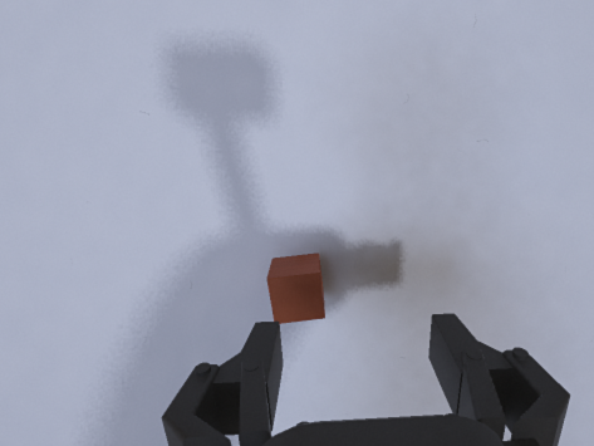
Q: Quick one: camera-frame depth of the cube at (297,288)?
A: It's roughly 192 millimetres from the lens.
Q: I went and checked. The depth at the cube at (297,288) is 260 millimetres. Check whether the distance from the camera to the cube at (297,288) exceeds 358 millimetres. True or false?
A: false
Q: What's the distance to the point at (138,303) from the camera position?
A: 316 millimetres from the camera.
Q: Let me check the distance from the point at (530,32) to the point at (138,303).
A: 386 millimetres
